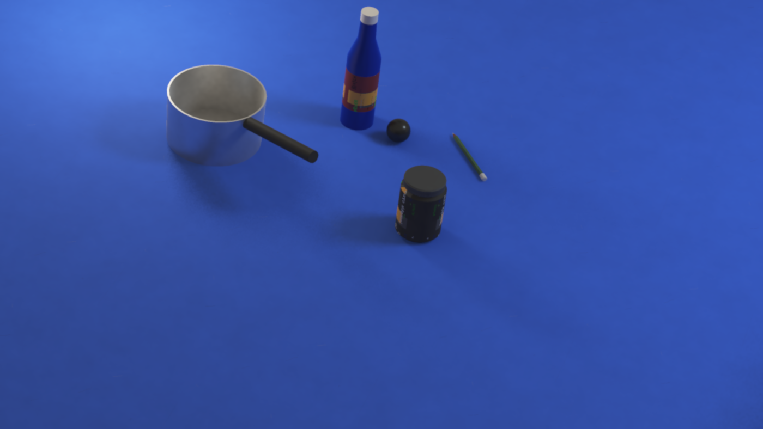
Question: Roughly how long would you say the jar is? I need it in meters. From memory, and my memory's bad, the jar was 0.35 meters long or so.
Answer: 0.13

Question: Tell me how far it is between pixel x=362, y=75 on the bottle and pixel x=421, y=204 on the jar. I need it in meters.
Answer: 0.32

